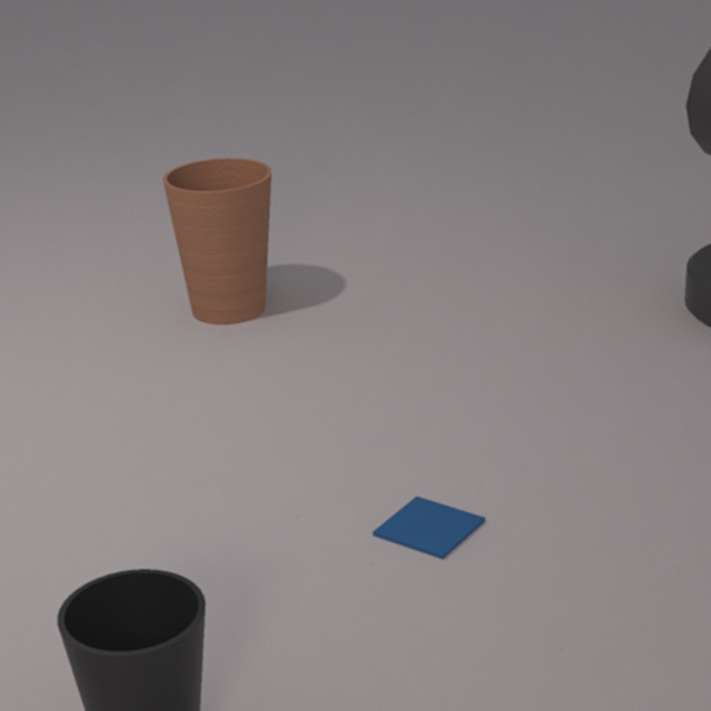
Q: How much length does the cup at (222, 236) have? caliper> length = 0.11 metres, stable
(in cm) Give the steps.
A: True size = 11.0 cm (given)
So the length is 11.0 cm.
